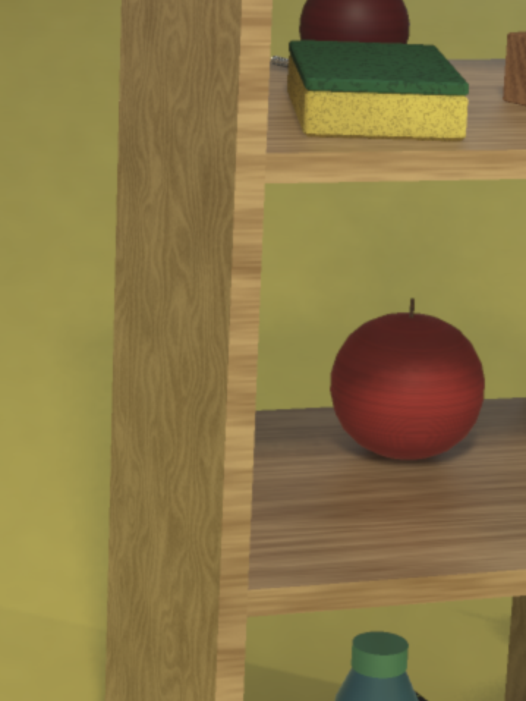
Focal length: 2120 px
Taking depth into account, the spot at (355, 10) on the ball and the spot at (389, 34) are 2.1 cm apart.
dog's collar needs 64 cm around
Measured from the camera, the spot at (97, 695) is 133.4 cm away.
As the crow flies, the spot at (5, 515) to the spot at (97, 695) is 31.3 cm.
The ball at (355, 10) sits 104.9 cm from the camera.
